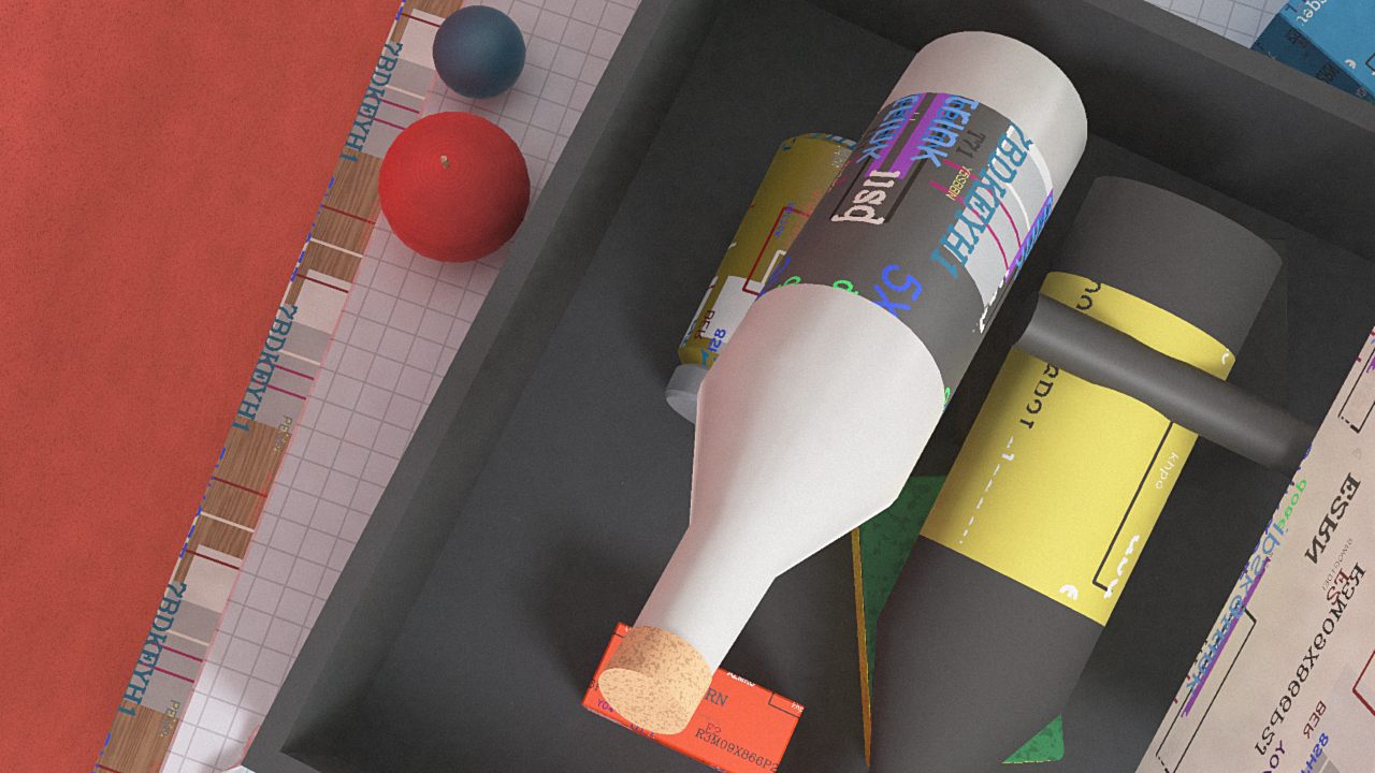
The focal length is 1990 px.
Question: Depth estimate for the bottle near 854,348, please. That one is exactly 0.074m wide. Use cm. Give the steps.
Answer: Actual size ≈ 7.4 cm (as stated)
Edges: (739, 325), (925, 445)
Size in the image = sqrt((925 - 739)^2 + (445 - 325)^2) = 221 px
Depth = focal length * actual size / size in the image = 1990 * 7.4 / 221 = 66.6 cm
